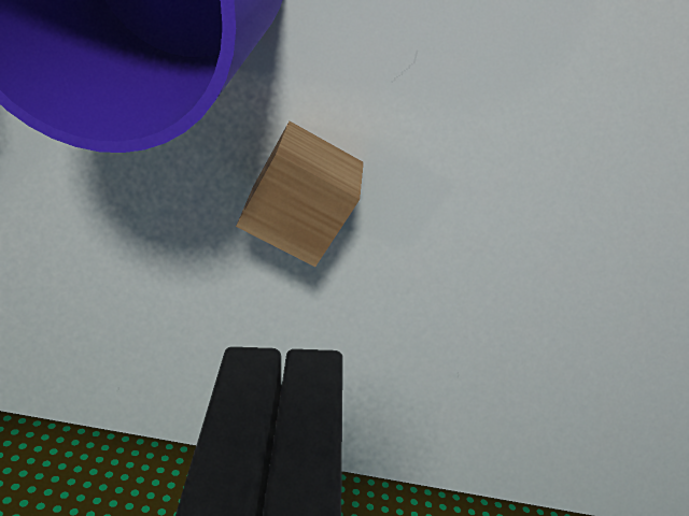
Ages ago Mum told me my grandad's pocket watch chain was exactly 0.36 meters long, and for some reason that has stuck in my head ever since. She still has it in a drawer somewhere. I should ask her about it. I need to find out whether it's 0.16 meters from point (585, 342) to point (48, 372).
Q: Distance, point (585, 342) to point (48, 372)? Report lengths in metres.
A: 0.25
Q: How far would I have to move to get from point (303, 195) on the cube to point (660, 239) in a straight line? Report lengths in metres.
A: 0.14
